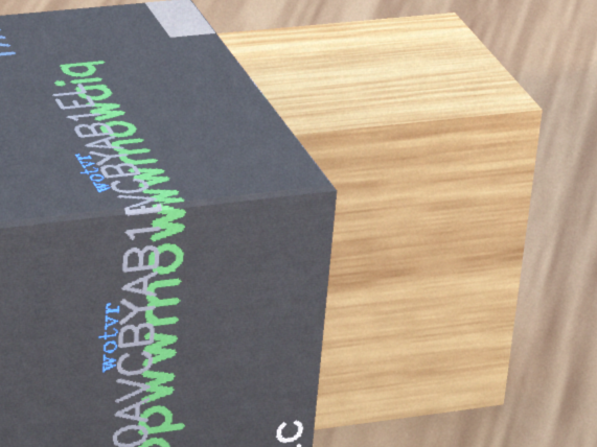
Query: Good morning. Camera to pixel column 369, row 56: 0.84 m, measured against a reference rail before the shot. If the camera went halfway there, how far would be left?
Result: 0.42 m
